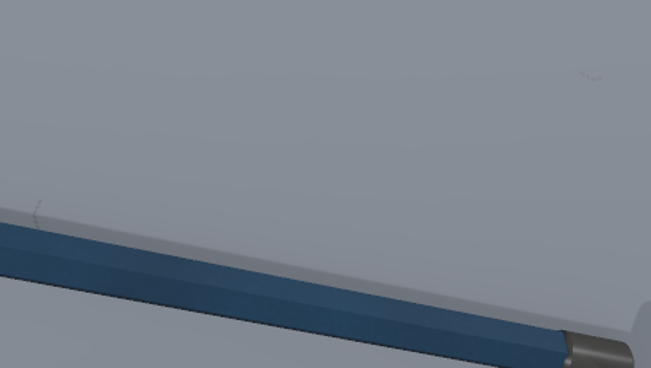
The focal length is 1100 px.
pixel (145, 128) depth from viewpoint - 0.173m.
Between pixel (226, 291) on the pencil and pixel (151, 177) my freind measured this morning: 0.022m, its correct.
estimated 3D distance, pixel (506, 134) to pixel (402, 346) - 0.04m.
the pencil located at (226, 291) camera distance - 0.175m.
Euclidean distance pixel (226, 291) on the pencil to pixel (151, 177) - 0.022m.
